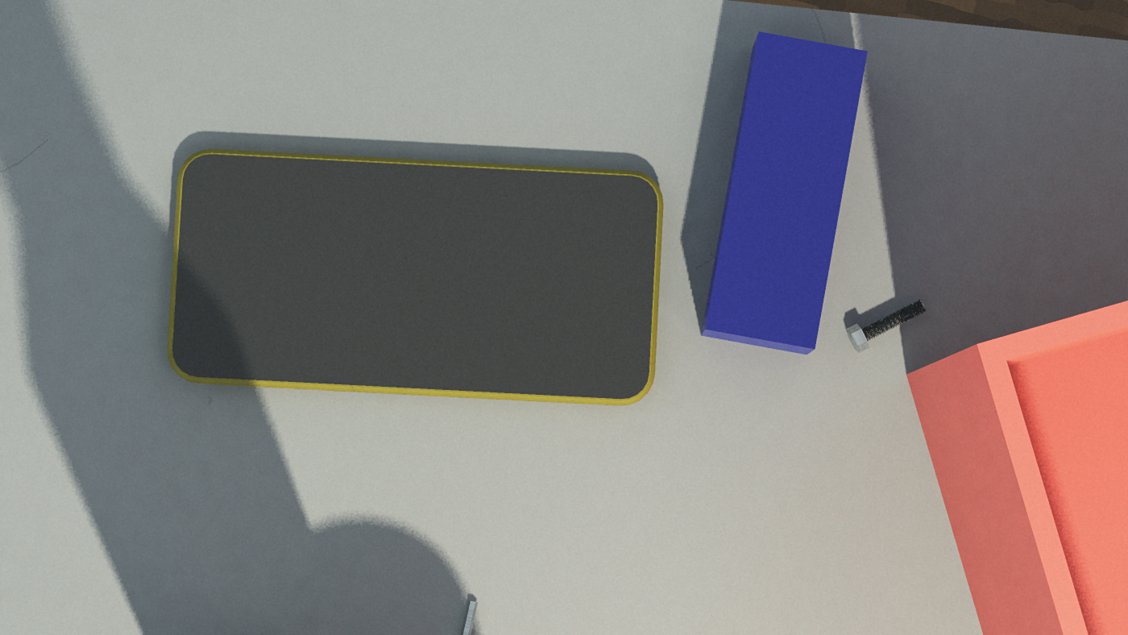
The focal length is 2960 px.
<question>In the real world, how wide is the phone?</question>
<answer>3.1 inches.</answer>
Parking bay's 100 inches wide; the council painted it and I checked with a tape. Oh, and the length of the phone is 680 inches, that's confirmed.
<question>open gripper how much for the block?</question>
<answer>1.4 inches.</answer>
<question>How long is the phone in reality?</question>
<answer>It looks closer to 6.3 inches, so I'd double-check that 680 inches.</answer>
